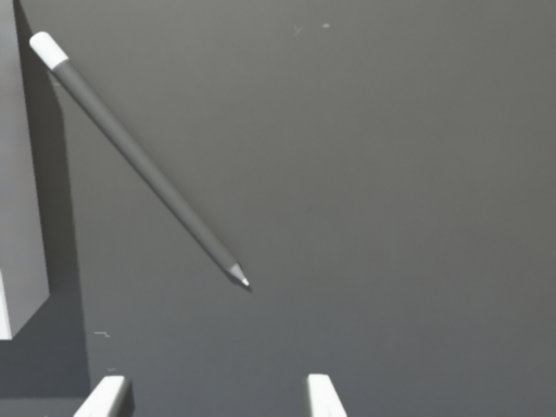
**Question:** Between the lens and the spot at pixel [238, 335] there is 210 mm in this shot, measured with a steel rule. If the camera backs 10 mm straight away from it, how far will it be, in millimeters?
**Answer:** 220 mm

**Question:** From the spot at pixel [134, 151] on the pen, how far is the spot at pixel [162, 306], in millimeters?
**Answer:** 74 mm

